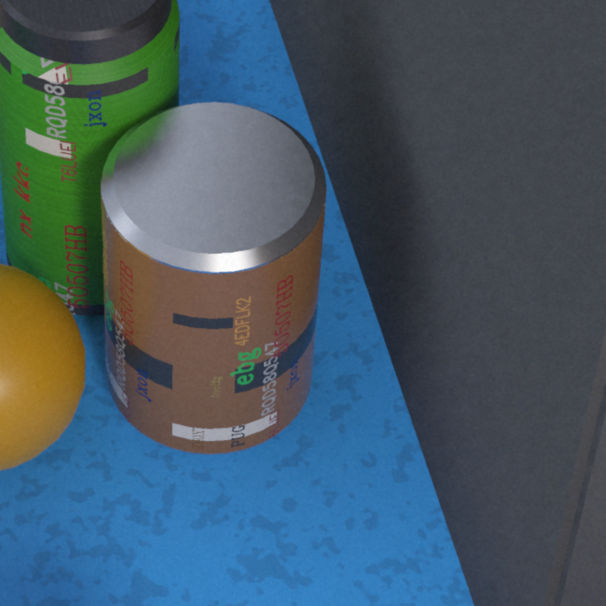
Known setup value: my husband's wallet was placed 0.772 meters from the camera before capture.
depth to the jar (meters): 0.802
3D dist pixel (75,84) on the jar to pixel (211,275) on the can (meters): 0.079
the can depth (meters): 0.782
